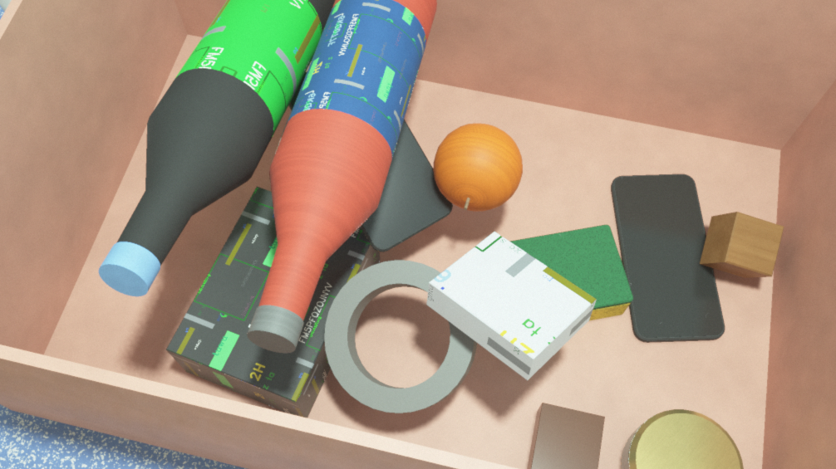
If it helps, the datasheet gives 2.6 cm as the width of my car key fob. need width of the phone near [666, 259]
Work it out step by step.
Depth ≈ 68.8 cm
Opposite edges: (622, 265), (702, 252)
Apparent size = √((702 - 622)² + (265 - 252)²) = 81 px
Focal length ≈ 800 px
Physical size = depth × apparent size / focal length = 68.8 × 81 / 800 = 7.0 cm
